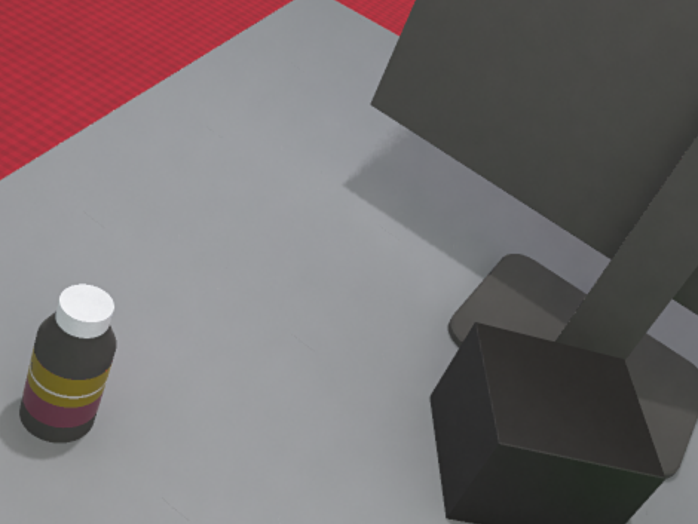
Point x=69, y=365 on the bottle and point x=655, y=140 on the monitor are 18 inches apart.
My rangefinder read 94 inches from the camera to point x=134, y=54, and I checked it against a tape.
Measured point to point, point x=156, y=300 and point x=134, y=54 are 70 inches apart.
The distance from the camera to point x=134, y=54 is 94 inches.
